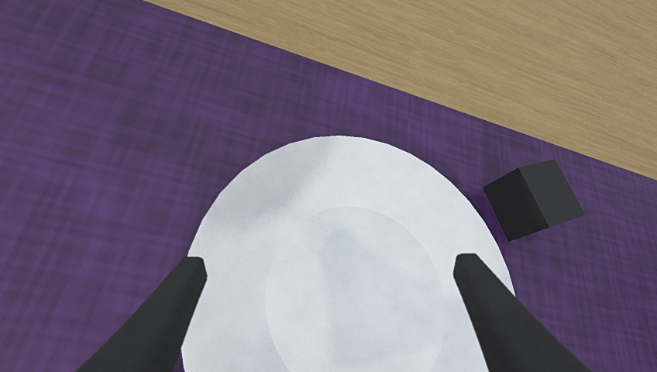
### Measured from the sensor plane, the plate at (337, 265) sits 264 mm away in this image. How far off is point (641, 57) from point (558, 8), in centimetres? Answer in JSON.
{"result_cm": 66.2}

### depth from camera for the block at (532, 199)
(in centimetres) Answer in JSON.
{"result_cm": 30.3}

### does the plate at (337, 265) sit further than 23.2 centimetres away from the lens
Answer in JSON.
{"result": true}

